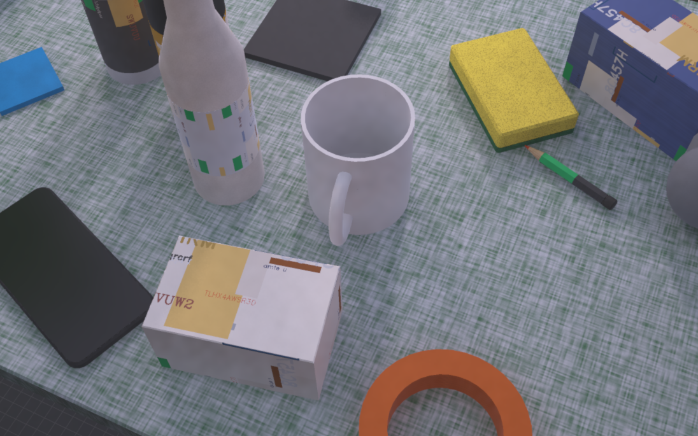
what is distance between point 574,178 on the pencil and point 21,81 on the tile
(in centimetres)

50 cm

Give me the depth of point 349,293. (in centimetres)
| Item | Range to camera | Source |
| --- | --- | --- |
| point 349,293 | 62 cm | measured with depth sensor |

62 cm

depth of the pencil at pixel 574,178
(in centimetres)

67 cm

